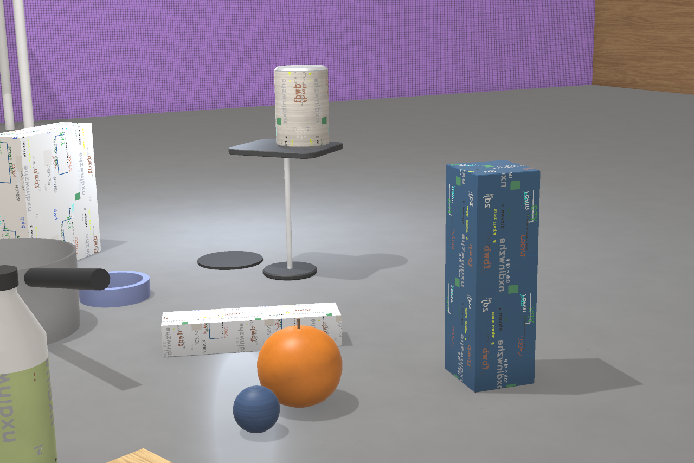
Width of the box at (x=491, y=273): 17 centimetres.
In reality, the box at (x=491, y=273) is 17 centimetres wide.
